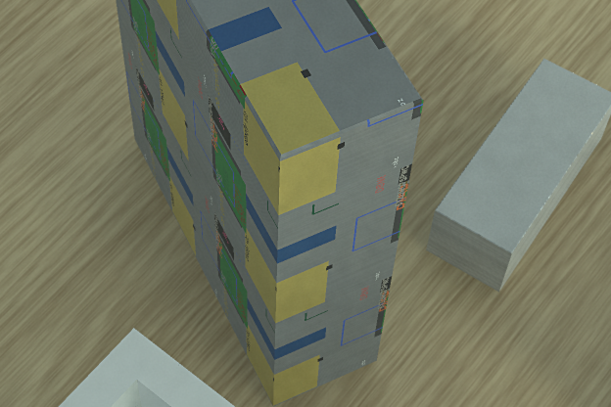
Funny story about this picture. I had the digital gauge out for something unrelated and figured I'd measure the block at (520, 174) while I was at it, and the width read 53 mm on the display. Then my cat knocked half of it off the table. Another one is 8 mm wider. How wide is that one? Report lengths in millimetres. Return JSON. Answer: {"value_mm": 61}
